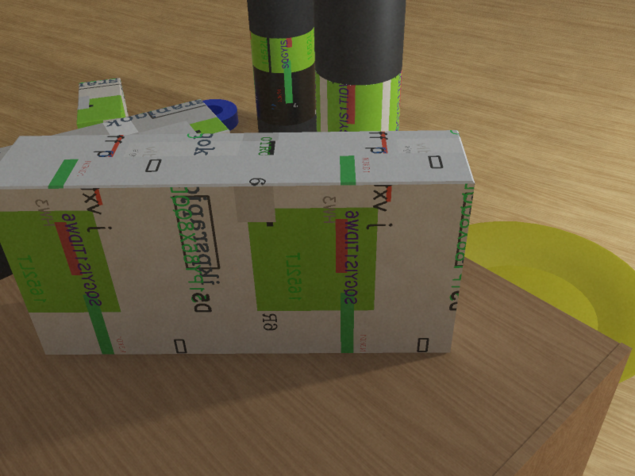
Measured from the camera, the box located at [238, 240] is 26.1 cm away.
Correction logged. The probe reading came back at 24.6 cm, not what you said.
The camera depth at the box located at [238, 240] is 24.6 cm.
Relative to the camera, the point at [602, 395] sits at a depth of 28.3 cm.
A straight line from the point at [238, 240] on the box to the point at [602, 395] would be 17 cm long.
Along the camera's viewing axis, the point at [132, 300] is 26.5 cm out.
